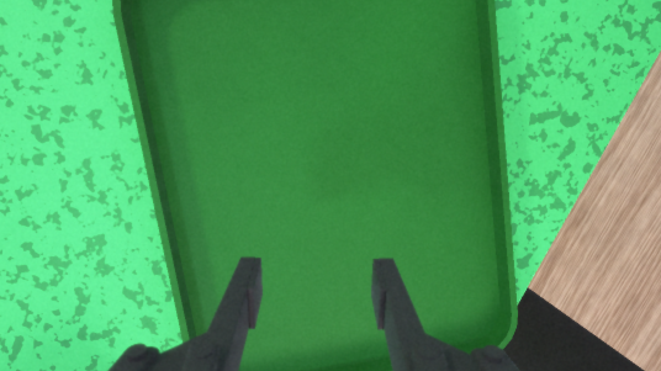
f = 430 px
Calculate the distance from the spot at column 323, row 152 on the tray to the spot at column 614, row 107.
approx. 150mm
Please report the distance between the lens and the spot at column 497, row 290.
approx. 227mm
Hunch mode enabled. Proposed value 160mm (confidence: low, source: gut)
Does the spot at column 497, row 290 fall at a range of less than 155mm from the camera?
no
